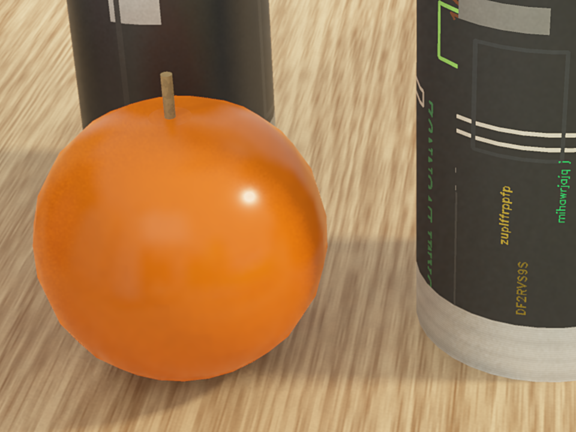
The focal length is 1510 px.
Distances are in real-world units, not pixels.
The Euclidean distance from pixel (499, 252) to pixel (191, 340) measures 69 mm.
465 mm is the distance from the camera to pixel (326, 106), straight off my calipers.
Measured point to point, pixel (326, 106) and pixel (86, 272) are 164 mm apart.
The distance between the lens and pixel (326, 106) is 465 mm.
